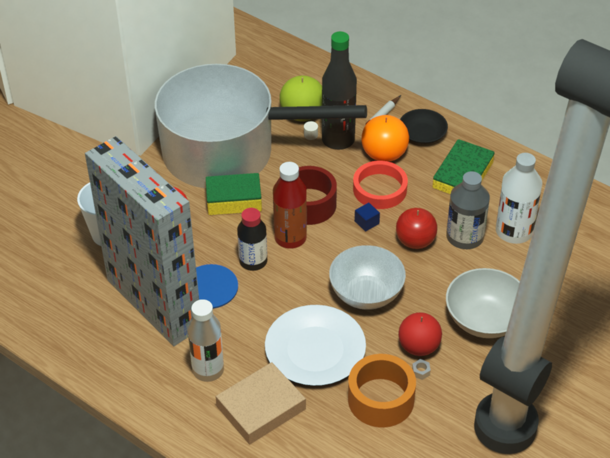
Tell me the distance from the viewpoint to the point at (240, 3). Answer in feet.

12.4ft

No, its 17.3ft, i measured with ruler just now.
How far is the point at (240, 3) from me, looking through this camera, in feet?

17.3ft

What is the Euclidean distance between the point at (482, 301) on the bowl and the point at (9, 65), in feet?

4.3ft

